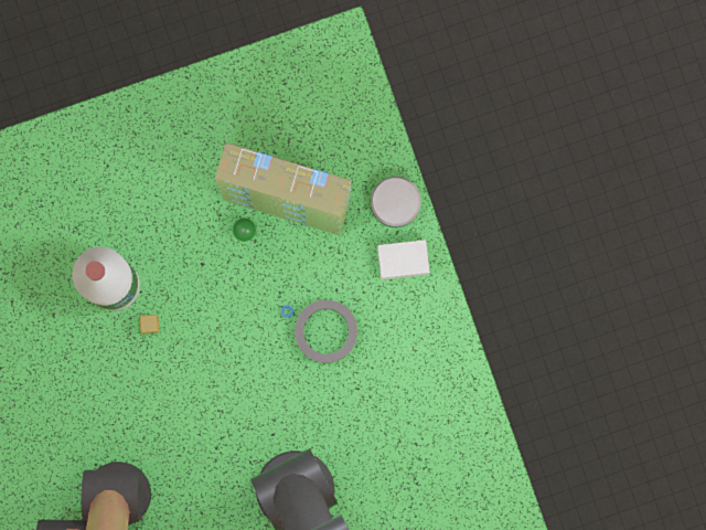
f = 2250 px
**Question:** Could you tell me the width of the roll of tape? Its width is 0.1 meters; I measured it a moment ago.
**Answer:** 0.1 meters

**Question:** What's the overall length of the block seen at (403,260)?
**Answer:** 0.08 meters

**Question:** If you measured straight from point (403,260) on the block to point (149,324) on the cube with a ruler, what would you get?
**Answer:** 0.42 meters

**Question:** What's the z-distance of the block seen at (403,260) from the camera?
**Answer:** 3.63 meters

